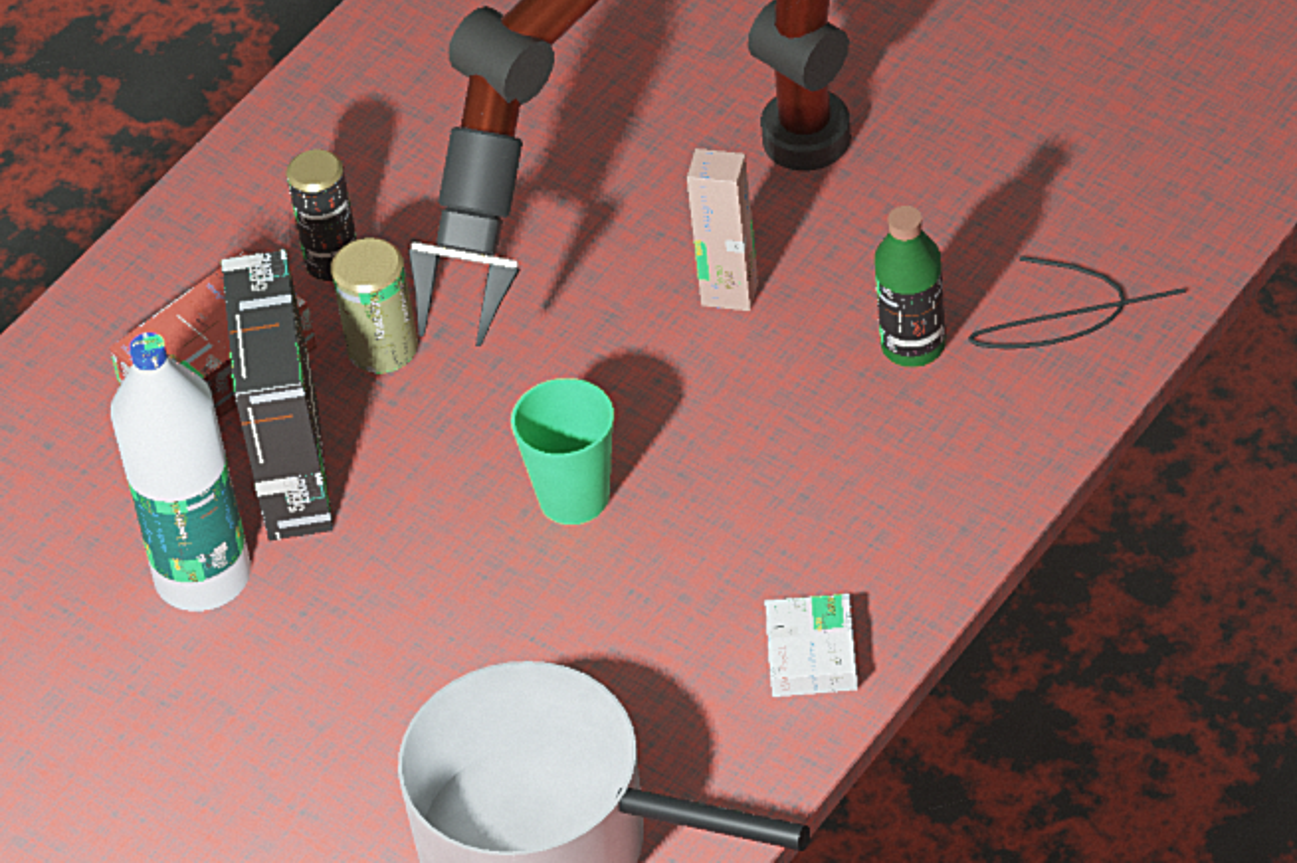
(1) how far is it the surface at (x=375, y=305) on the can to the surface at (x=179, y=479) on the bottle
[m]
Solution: 0.3 m.
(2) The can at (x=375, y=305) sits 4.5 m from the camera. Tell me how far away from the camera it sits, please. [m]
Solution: 4.5 m.
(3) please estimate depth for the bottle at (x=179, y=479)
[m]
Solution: 4.3 m.
